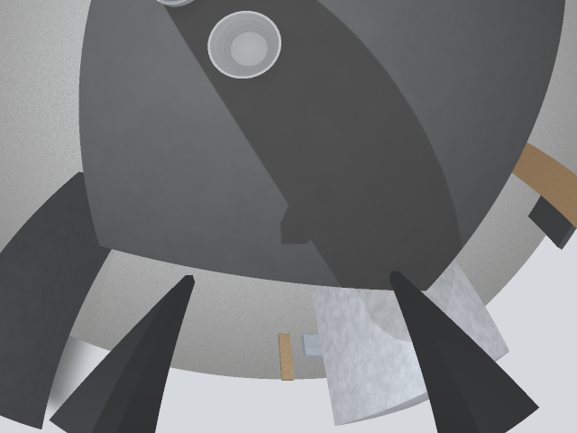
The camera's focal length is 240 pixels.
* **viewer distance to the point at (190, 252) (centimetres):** 53.6
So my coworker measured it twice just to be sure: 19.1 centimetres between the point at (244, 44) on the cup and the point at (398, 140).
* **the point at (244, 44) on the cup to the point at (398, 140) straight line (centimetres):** 19.1
